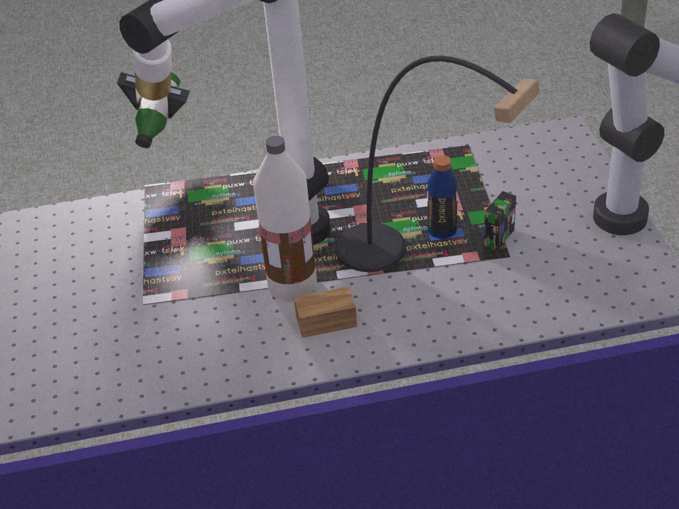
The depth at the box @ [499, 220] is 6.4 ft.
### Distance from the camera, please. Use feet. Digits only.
6.4

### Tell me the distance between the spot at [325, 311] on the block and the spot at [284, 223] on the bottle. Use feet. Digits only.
0.5

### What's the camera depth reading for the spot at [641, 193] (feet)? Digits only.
10.2

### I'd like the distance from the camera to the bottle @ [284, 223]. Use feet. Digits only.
5.9

